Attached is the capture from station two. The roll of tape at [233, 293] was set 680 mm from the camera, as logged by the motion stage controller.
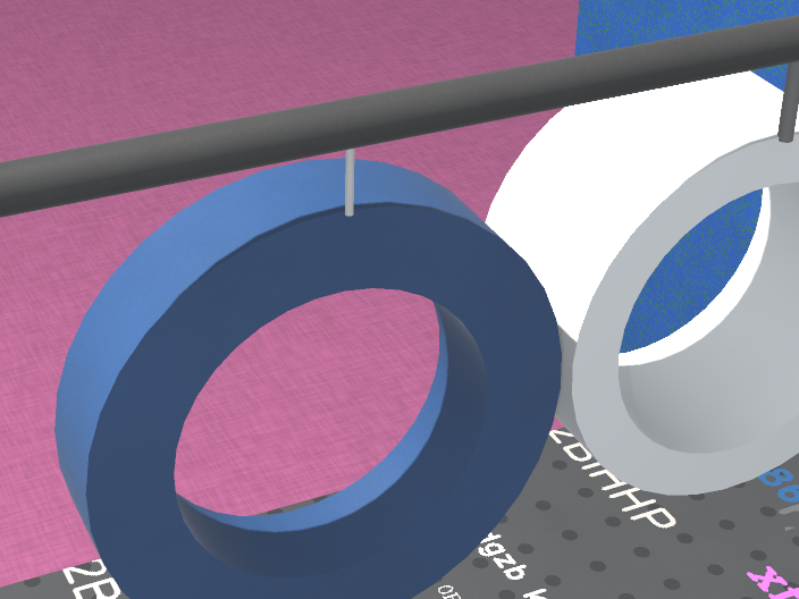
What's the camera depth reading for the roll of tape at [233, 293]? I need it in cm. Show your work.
Depth ≈ 68.0 cm (as stated)
Answer: 68.0 cm
